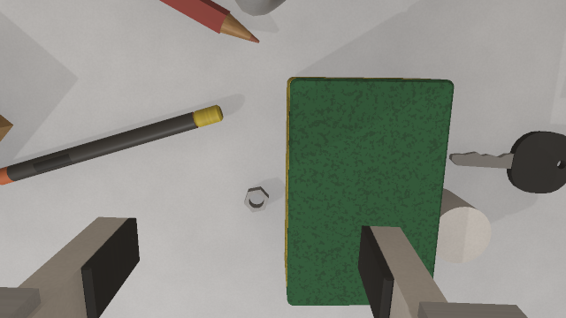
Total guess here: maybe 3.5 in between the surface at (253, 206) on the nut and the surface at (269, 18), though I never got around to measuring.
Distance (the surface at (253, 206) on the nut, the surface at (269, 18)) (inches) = 3.1
